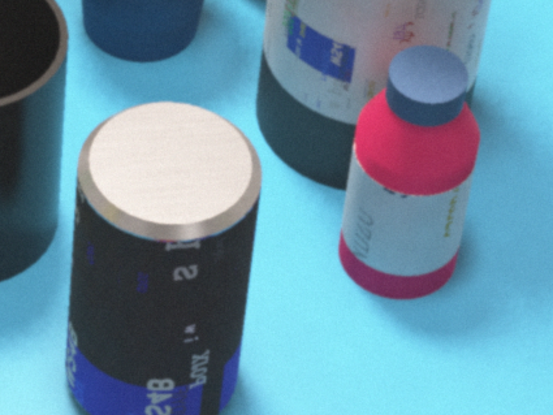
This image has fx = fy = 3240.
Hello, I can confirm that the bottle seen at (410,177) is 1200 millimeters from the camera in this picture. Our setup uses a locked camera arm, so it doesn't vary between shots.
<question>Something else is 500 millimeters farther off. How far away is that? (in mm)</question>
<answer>1700 millimeters</answer>
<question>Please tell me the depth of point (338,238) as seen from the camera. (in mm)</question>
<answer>1271 millimeters</answer>
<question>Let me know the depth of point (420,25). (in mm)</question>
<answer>1218 millimeters</answer>
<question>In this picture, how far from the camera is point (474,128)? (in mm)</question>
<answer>1211 millimeters</answer>
